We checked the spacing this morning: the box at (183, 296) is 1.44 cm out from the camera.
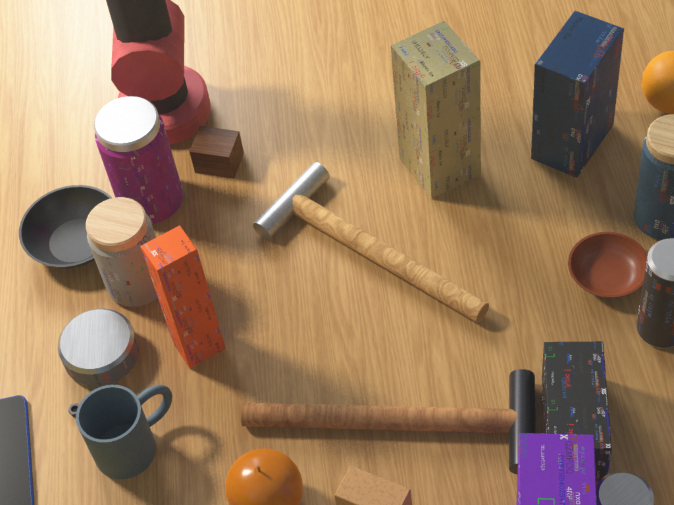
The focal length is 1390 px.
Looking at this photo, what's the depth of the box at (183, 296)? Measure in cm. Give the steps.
1.44 cm can't be right, so I'll go by the picture.
True span ≈ 5.2 cm
Opposite edges: (161, 305), (208, 289)
Span in the image = sqrt((208 - 161)^2 + (305 - 289)^2) = 50 px
Distance = focal length * true span / span in the image = 1390 * 5.2 / 50 = 144.6 cm
